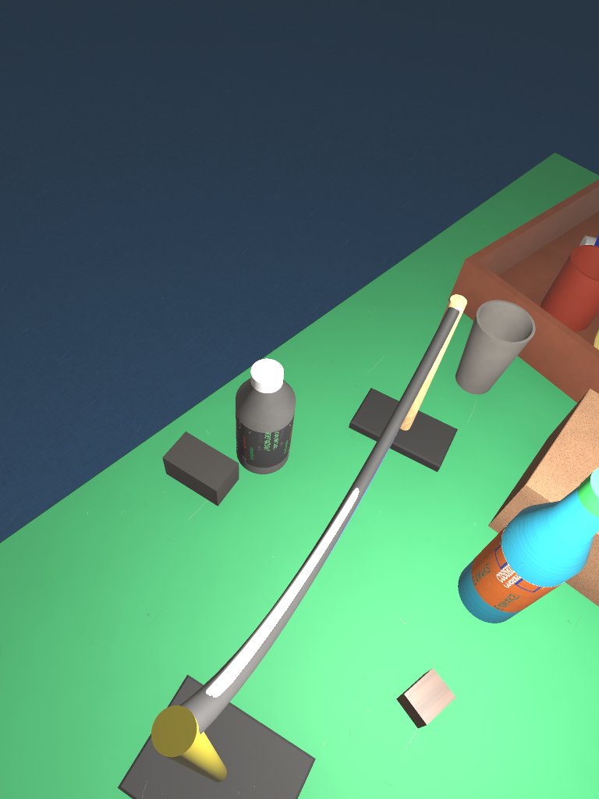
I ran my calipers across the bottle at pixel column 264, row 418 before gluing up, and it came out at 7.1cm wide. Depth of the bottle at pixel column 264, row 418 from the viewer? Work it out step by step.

Real size ≈ 7.1 cm (your figure)
Opposite edges: (235, 416), (293, 416)
Size in the image = 293 − 235 = 58 px
Focal length ≈ 560 px
Distance from the camera = focal length × real size / size in the image = 560 × 7.1 / 58 = 68.6 cm
